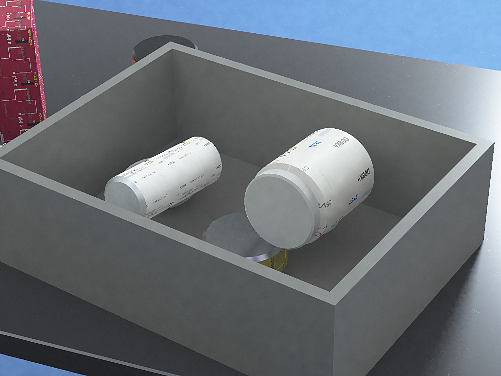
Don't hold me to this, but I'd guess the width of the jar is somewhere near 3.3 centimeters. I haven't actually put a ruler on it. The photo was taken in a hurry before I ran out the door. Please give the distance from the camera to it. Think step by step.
Real span ≈ 8.3 cm
Opposite edges: (284, 152), (334, 224)
Span in the image = √((334 − 284)² + (224 − 152)²) = 88 px
Focal length ≈ 1200 px
Distance from the camera = focal length × real span / span in the image = 1200 × 8.3 / 88 = 113.2 cm
